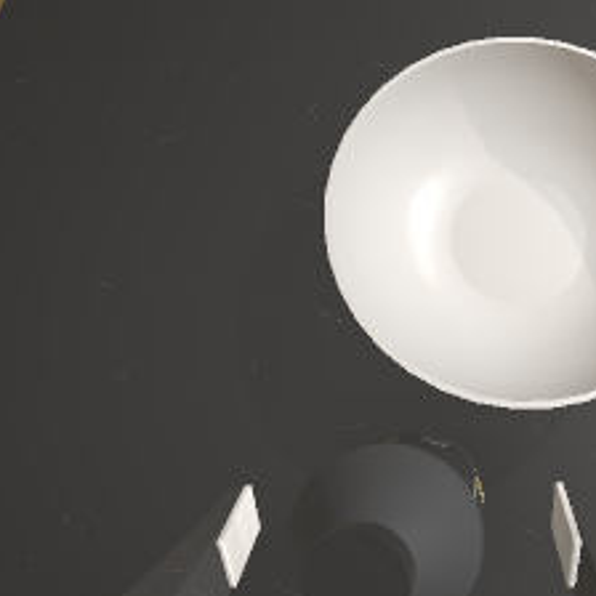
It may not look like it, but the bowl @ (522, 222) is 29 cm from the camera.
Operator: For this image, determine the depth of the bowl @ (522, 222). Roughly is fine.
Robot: Seen from the camera, the bowl @ (522, 222) lies at a depth of 29 cm.
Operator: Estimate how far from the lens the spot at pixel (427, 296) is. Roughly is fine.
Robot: The spot at pixel (427, 296) has a depth from the camera of 29 cm.
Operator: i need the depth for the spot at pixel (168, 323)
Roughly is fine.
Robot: The z-distance from the camera to the spot at pixel (168, 323) is 35 cm.
